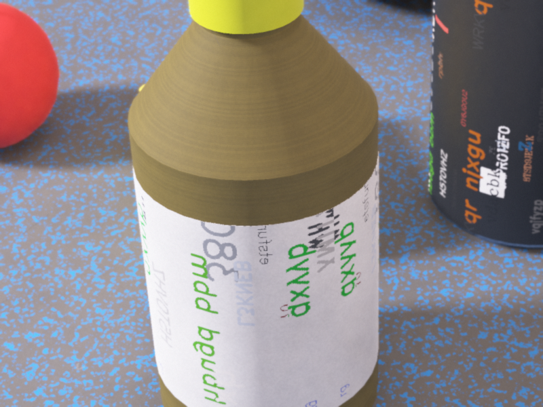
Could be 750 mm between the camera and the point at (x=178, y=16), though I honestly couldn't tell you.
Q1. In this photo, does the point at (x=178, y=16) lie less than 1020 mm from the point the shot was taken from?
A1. yep

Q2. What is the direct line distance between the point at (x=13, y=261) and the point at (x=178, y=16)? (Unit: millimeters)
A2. A straight line from the point at (x=13, y=261) to the point at (x=178, y=16) would be 190 mm long.

